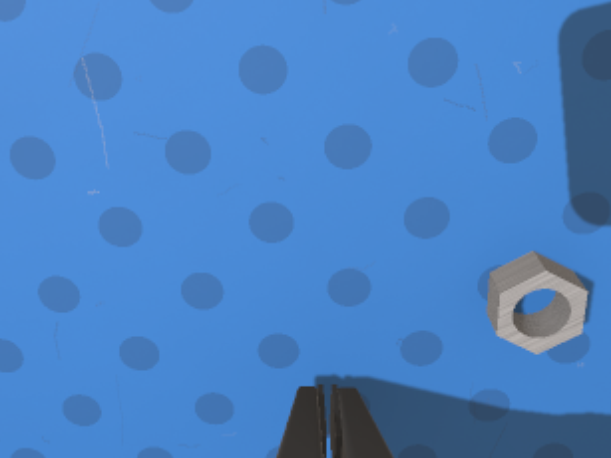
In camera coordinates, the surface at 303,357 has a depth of 0.152 m.
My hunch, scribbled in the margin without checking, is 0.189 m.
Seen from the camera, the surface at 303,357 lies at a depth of 0.152 m.
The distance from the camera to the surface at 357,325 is 0.149 m.
